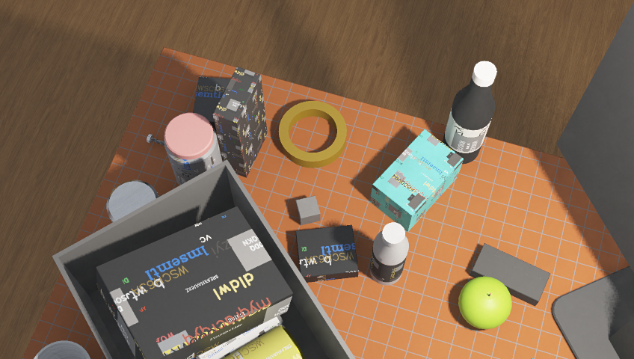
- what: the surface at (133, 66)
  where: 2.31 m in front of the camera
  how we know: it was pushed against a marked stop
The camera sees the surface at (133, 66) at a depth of 2.31 m.
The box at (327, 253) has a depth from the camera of 1.24 m.
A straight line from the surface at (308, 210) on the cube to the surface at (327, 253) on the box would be 0.07 m long.
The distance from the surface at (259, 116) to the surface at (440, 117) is 1.07 m.
